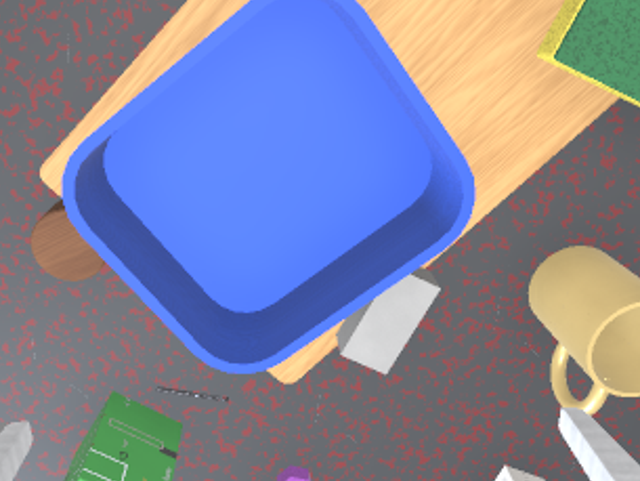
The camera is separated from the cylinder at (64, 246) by 0.396 metres.
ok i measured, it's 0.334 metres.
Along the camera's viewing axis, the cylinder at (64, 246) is 0.334 metres out.
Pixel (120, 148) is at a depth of 0.343 metres.
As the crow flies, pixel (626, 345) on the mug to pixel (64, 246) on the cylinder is 0.318 metres.
